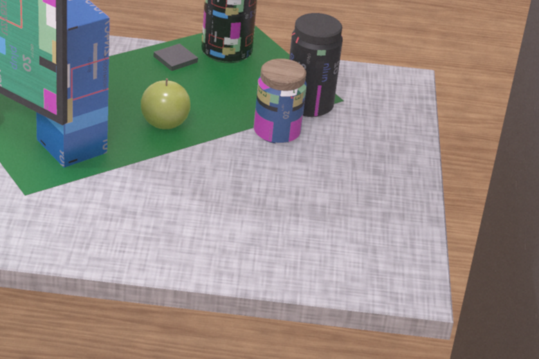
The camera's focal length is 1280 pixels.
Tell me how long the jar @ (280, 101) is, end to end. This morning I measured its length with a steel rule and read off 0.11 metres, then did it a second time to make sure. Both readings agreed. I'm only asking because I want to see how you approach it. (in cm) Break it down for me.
Real size = 11.0 cm (from the question)
There's nothing to calculate: the length is 11.0 cm.
